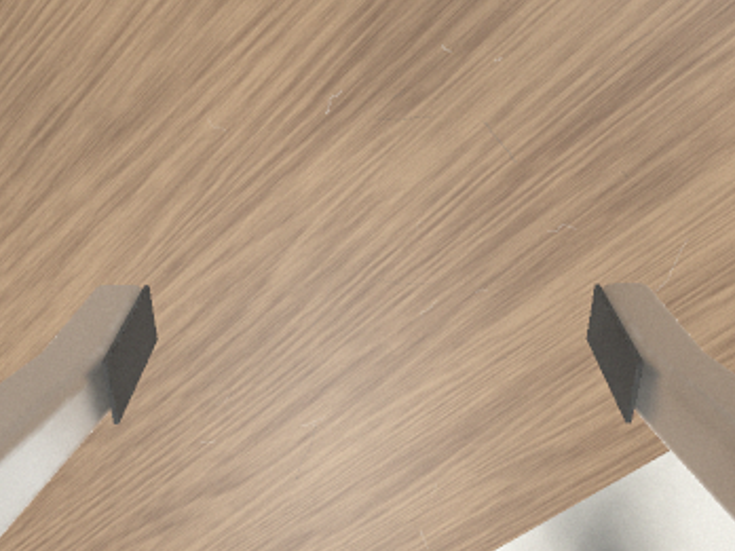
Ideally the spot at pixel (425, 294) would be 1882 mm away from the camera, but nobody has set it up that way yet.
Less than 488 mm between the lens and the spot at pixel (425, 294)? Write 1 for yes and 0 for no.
1
